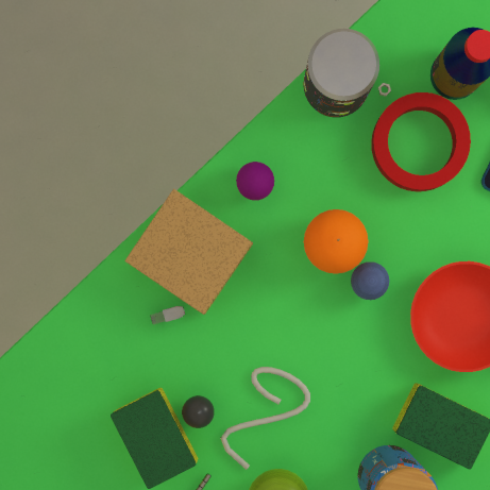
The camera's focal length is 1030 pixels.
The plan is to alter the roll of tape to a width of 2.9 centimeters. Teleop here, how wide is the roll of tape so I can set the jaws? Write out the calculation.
Distance from the camera: about 114.8 cm
Endpoints: (385, 177), (456, 106)
Apparent span = sqrt((456 - 385)^2 + (177 - 106)^2) = 100 px
Real span = distance from the camera * apparent span / focal length = 114.8 * 100 / 1030 = 11.1 cm
